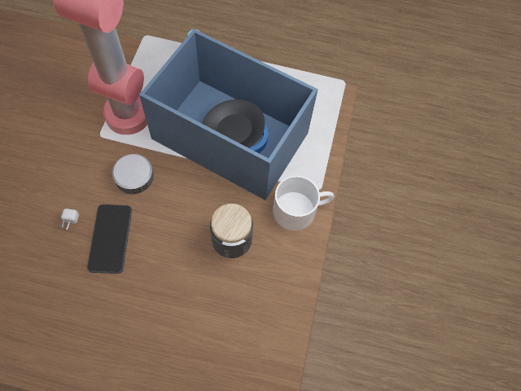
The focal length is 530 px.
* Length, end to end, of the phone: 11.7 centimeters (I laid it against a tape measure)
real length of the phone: 11.7 centimeters
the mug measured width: 9.1 centimeters
